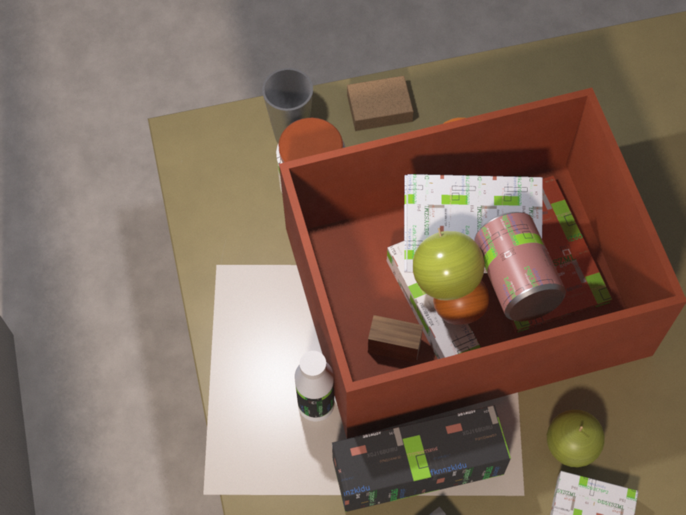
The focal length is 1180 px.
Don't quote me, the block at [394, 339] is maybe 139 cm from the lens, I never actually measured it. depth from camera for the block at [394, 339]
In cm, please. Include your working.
Physical size: about 6.3 cm
Edge pixels: (369, 333), (419, 344)
Size in pixels = sqrt((419 - 369)^2 + (344 - 333)^2) = 51 px
Distance from the camera = focal length * physical size / size in pixels = 1180 * 6.3 / 51 = 145.8 cm
